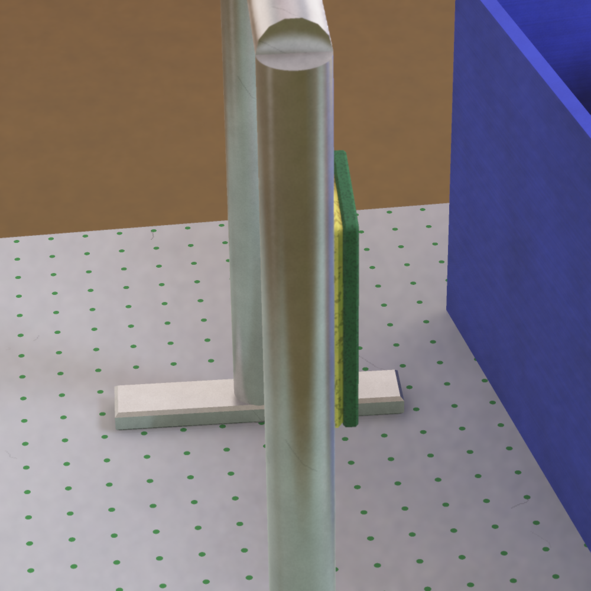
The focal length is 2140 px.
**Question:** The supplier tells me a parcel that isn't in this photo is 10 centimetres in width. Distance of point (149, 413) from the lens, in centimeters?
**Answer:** About 117.8 centimetres

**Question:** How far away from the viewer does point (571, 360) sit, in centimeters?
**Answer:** About 107.5 centimetres

